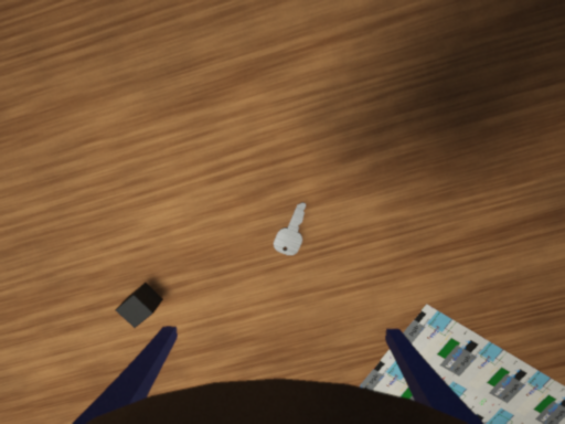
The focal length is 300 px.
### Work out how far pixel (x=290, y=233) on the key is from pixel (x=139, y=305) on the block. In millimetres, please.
About 123 millimeters apart.

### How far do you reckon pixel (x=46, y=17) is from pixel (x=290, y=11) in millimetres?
~155 millimeters

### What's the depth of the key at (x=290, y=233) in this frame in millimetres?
Its depth is about 222 millimeters.

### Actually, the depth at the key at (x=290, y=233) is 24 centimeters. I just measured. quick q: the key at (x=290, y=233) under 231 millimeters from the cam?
no

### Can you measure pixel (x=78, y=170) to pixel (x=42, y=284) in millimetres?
I get 107 millimeters.

